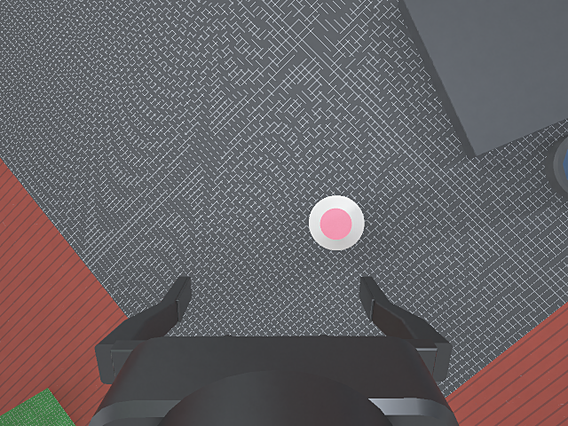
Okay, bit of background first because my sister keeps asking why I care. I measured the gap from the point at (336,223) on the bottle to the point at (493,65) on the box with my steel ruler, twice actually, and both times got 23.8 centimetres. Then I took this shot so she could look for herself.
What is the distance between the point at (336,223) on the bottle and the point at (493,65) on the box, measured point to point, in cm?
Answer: 23.8 centimetres
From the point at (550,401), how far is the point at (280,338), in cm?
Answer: 117.5 centimetres
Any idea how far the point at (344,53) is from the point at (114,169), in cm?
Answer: 30.9 centimetres
